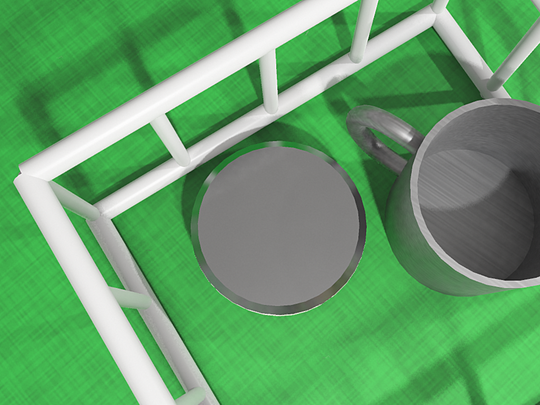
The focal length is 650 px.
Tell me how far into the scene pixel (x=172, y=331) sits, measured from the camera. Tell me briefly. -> The depth of pixel (x=172, y=331) is 32.7cm.
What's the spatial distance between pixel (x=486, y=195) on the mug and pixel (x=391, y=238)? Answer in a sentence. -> As the crow flies, pixel (x=486, y=195) on the mug to pixel (x=391, y=238) is 5.8cm.
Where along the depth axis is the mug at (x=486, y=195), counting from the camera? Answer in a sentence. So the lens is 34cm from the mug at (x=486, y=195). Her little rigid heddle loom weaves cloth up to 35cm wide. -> The z-distance from the camera to the mug at (x=486, y=195) is 34cm.
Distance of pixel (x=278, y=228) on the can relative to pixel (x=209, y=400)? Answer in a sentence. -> As the crow flies, pixel (x=278, y=228) on the can to pixel (x=209, y=400) is 9.1cm.
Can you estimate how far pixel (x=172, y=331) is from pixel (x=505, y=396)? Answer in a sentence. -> The segment joining pixel (x=505, y=396) and pixel (x=172, y=331) has a length of 17.1cm.
